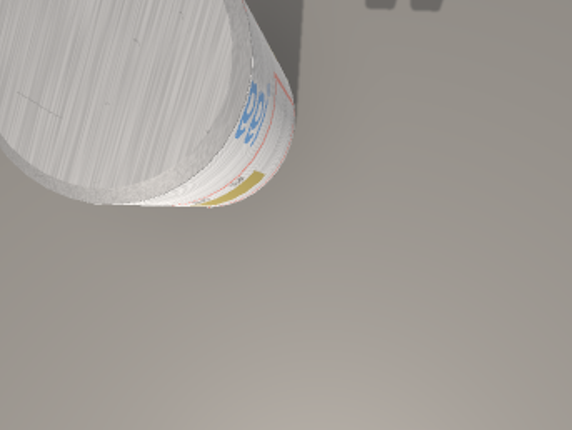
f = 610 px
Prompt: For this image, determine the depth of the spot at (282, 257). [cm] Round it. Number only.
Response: 26

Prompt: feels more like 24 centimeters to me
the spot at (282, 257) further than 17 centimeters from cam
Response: Yes.

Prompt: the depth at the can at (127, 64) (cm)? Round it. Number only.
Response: 15

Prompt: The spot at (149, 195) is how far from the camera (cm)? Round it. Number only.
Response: 16

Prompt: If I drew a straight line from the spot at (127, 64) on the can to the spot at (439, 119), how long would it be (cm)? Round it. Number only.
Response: 14

